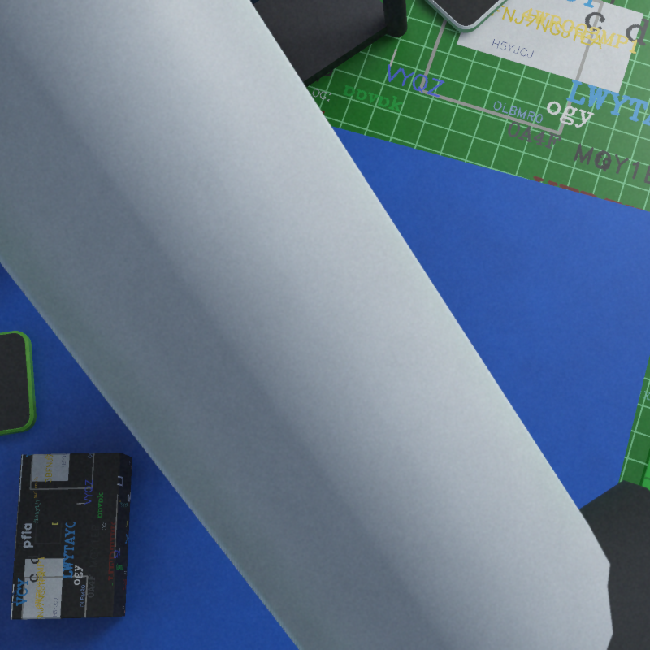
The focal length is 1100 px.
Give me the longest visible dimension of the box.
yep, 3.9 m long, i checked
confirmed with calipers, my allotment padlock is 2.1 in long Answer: I think there's been a mix-up: it looks like 3.9 in, not 3.9 m.
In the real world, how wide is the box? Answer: Around 2.7 in
